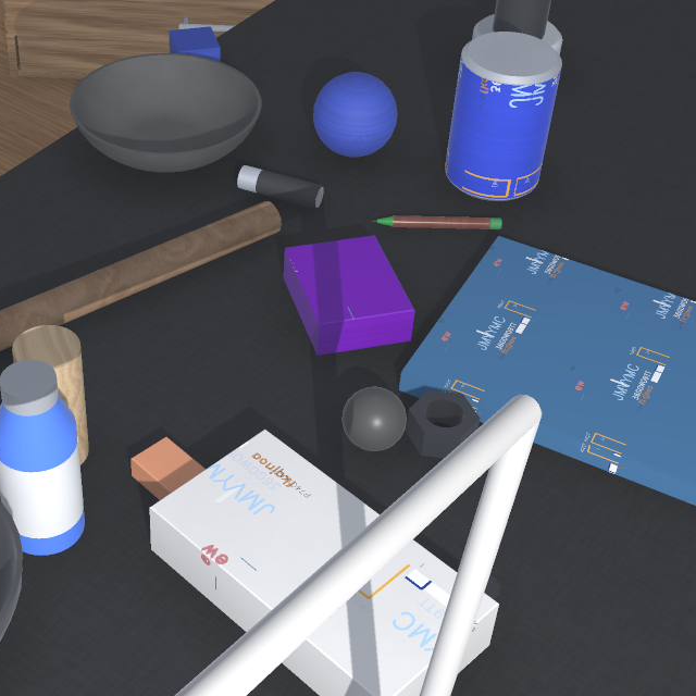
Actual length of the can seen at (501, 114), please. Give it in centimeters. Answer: 12.6 cm or so.
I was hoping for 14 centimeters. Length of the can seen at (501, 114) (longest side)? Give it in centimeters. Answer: Estimated 12.6 cm.
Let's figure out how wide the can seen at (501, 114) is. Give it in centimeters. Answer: Maybe 7.3 cm.
